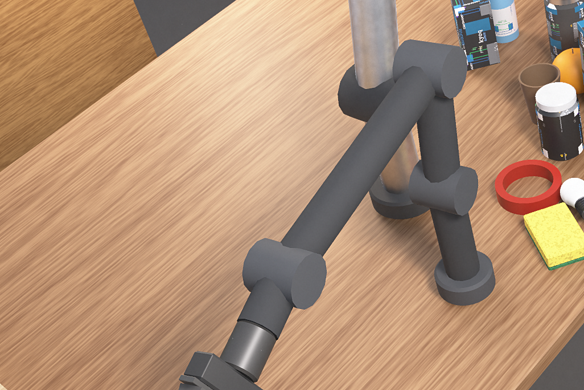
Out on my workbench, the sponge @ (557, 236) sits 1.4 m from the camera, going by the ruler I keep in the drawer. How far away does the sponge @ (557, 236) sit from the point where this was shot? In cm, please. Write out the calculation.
Depth ≈ 140.0 cm, as given
No estimate is needed, so the answer is 140.0 cm.
